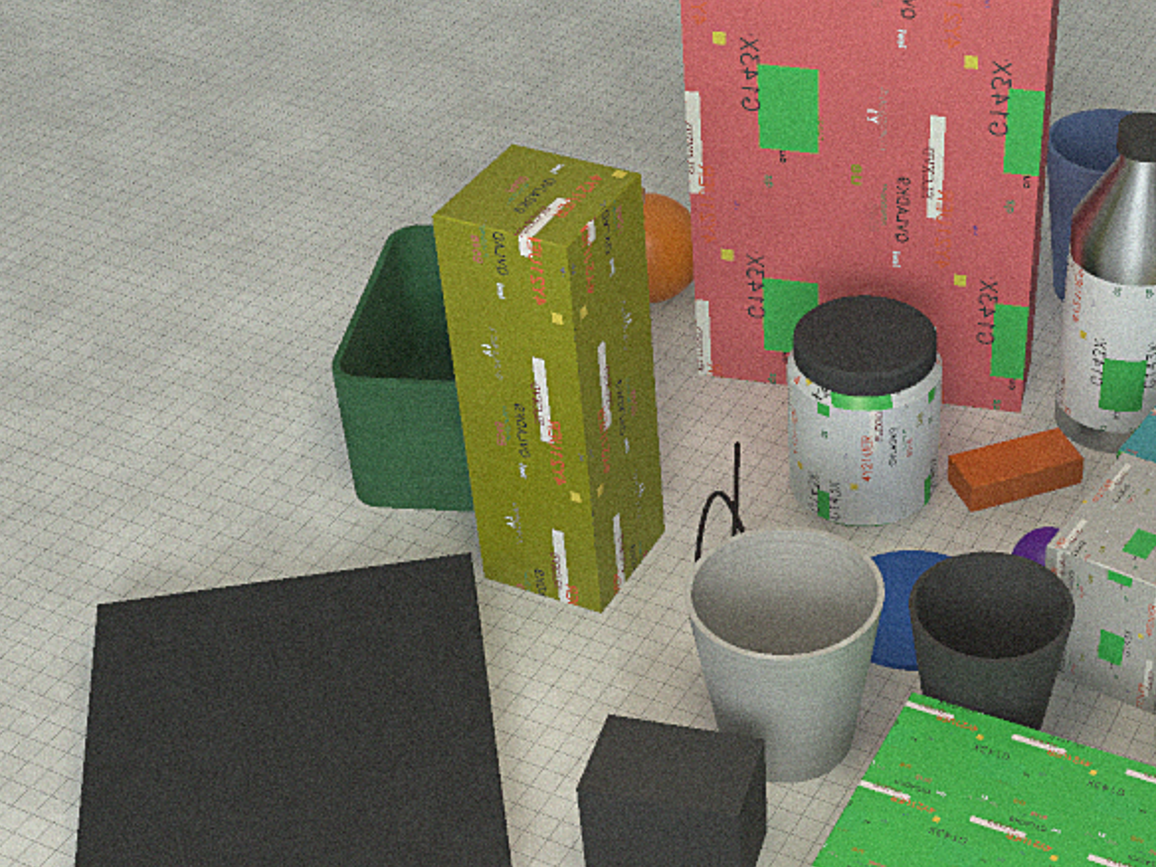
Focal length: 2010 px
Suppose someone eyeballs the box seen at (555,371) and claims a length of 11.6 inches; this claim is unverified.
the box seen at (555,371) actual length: 9 inches
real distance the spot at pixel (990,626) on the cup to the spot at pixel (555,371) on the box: 9.4 inches
